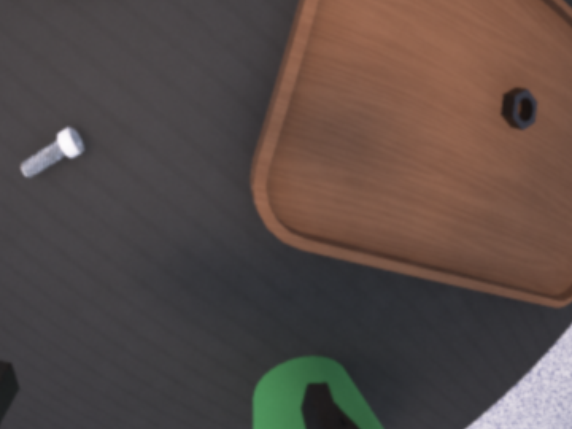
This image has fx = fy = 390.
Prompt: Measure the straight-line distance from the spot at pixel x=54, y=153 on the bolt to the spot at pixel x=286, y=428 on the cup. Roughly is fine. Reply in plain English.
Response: 16 centimeters or so.

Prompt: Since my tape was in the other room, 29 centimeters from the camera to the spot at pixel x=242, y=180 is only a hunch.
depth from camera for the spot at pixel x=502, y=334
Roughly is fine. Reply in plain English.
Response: The camera is 25 centimeters from the spot at pixel x=502, y=334.

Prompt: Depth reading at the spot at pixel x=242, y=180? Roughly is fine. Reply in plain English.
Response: Close to 17 centimeters.

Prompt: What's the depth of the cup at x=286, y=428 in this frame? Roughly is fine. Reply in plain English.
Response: Estimated at 17 centimeters.

